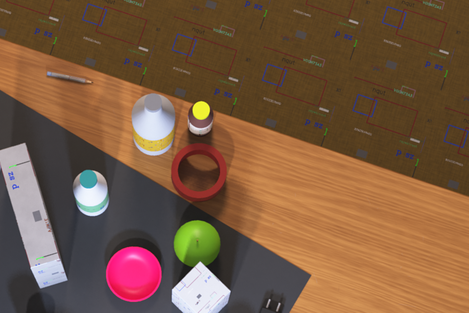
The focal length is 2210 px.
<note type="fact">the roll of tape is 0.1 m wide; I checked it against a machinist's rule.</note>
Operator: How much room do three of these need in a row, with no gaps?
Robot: 0.3 m.
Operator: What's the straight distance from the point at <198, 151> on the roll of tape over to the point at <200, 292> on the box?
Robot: Around 0.32 m.
